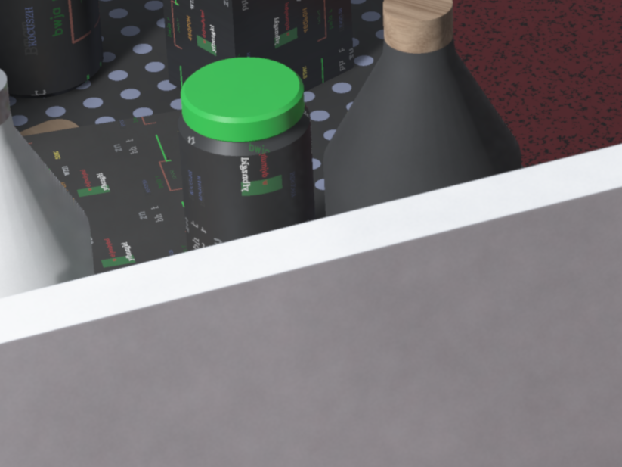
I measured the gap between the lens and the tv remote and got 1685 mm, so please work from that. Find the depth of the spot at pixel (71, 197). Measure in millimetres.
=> The depth is 1477 mm.
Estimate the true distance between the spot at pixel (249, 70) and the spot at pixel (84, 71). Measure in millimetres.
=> They're about 275 mm apart.
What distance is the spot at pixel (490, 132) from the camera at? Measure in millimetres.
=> Around 1490 mm.
